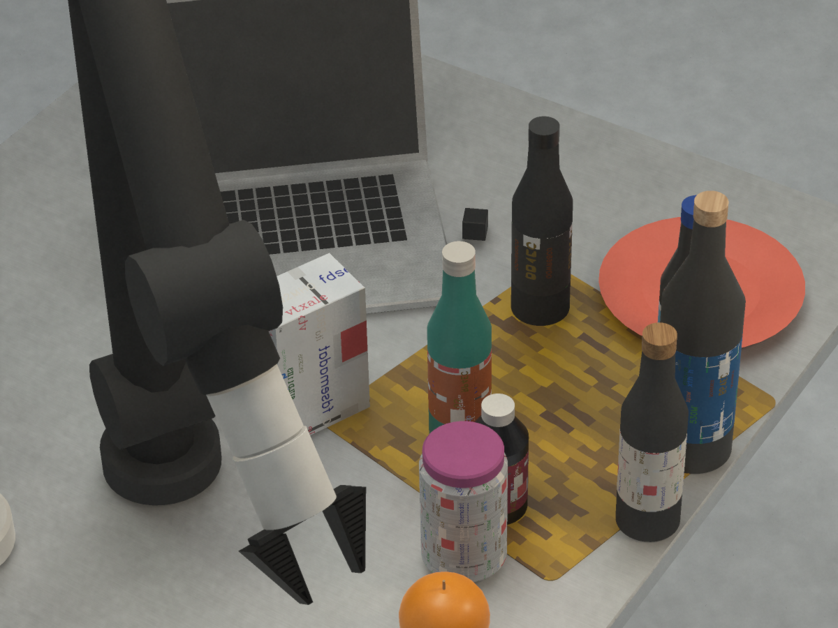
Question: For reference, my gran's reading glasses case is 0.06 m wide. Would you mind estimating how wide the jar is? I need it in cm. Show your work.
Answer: Depth ≈ 219.2 cm
Edges: (420, 501), (507, 501)
Size in the image = 507 − 420 = 87 px
Focal length ≈ 2480 px
Real size = depth × size in the image ÷ focal length = 219.2 × 87 ÷ 2480 = 7.7 cm
